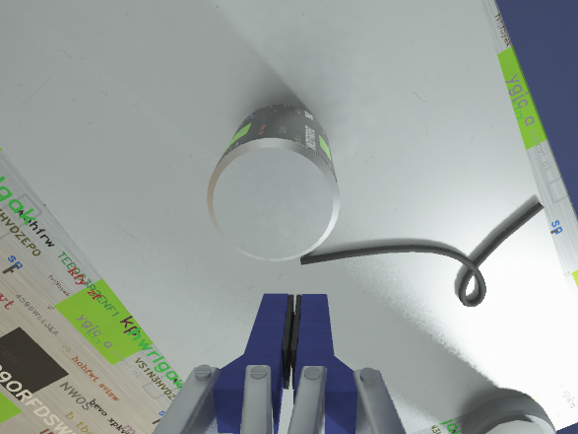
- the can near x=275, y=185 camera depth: 0.243 m.
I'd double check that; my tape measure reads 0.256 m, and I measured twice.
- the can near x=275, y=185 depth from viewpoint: 0.256 m.
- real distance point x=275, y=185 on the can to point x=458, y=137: 0.183 m.
